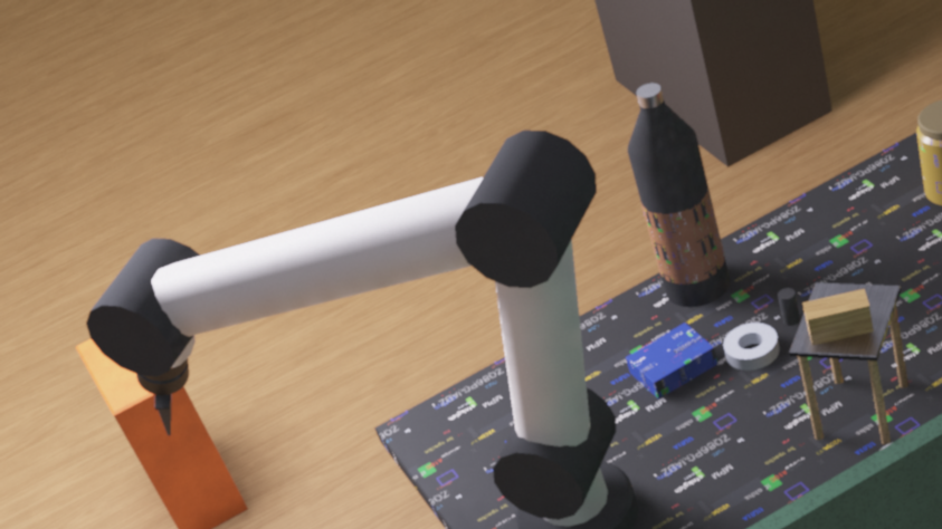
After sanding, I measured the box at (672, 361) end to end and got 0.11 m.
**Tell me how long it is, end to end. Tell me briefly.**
The true length of the box at (672, 361), not its pixel size, is 0.11 m.

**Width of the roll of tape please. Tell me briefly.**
The width across the roll of tape works out to 0.08 m.

